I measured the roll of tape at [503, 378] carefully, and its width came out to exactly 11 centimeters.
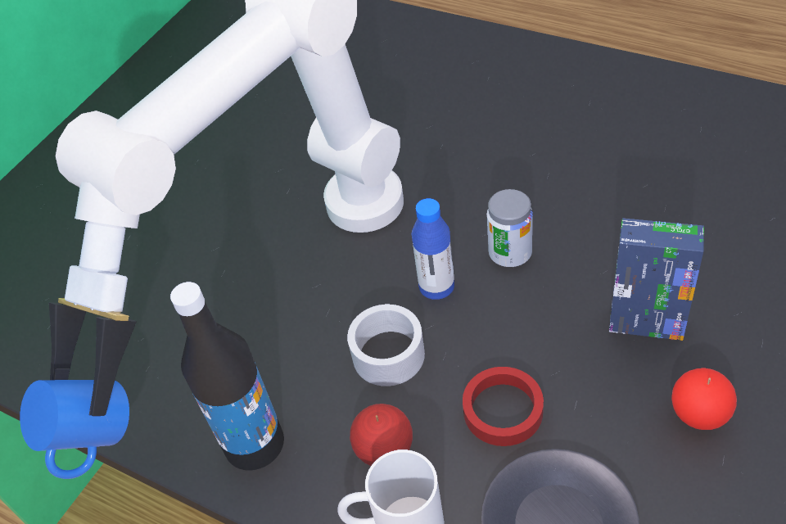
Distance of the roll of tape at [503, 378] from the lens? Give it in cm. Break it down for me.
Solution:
True size ≈ 11.0 cm (as stated)
Opposite edges: (463, 406), (543, 406)
Size in pixels = 543 - 463 = 80 px
Focal length ≈ 910 px
Depth = focal length × true size / size in pixels = 910 × 11.0 / 80 = 125.1 cm
